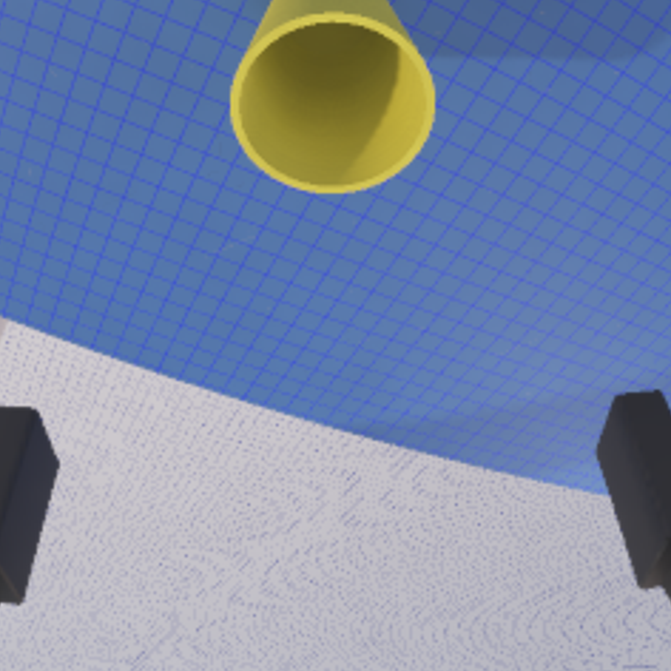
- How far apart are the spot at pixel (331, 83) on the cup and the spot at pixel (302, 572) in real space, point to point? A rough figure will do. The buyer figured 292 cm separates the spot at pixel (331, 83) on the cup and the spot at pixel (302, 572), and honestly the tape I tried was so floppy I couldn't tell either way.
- About 246 cm apart.
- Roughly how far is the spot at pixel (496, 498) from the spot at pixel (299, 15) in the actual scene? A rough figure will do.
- 219 cm or so.
